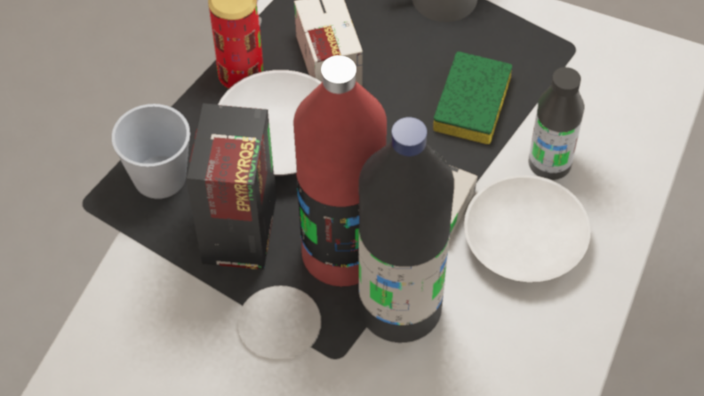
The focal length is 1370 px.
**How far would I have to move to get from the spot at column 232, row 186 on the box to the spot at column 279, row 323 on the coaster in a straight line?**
Straight line: 17 centimeters.

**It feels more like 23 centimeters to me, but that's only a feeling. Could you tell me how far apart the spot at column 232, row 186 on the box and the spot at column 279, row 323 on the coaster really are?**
My estimate is 17 centimeters.

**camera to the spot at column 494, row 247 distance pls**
Its depth is about 148 centimeters.

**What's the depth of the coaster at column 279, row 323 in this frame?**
Roughly 143 centimeters.

